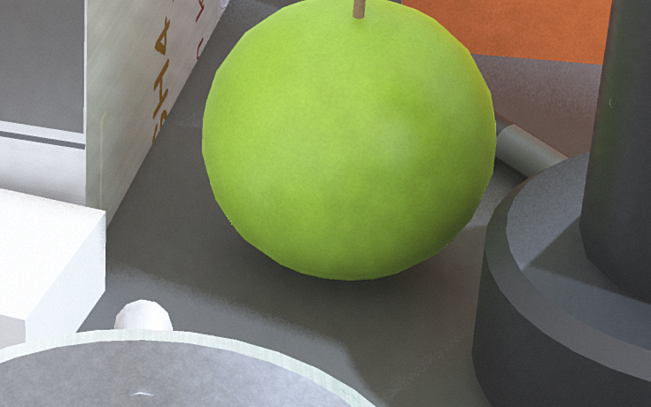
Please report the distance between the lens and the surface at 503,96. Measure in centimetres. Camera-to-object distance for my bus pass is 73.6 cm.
around 57.8 cm
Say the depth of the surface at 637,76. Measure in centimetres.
around 42.1 cm
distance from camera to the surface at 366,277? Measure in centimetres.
around 48.8 cm
